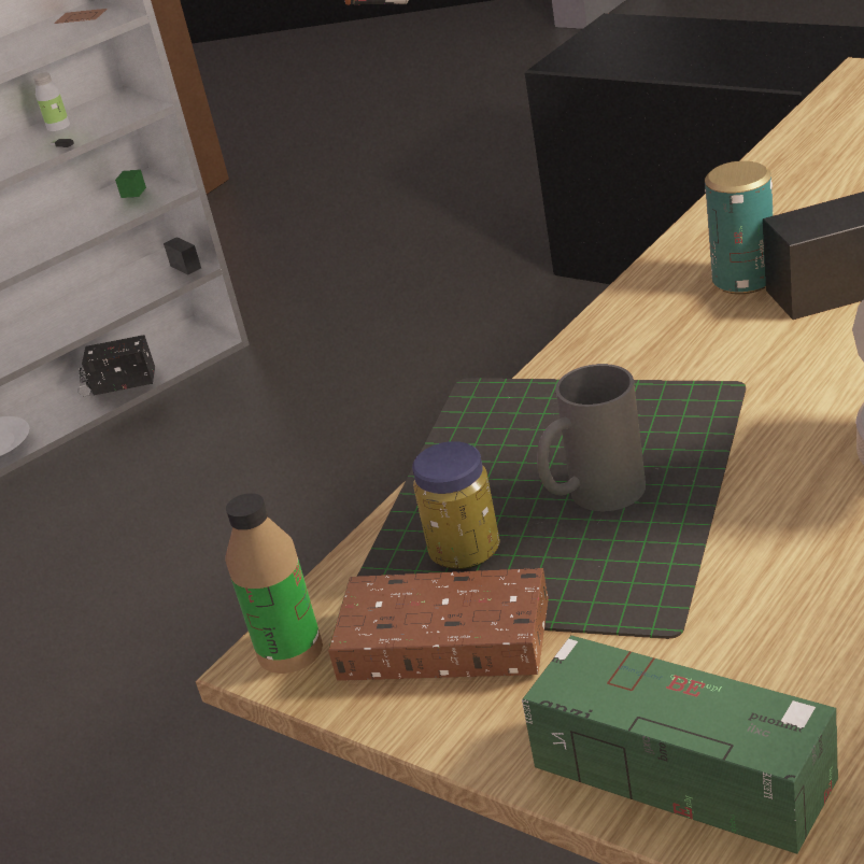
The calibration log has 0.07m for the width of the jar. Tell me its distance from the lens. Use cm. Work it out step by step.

Real span ≈ 7.0 cm (your figure)
Opposite edges: (419, 512), (491, 498)
Span in pixels = √((491 − 419)² + (512 − 498)²) = 73 px
Focal length ≈ 1530 px
Distance = focal length × real span / span in pixels = 1530 × 7.0 / 73 = 146.7 cm
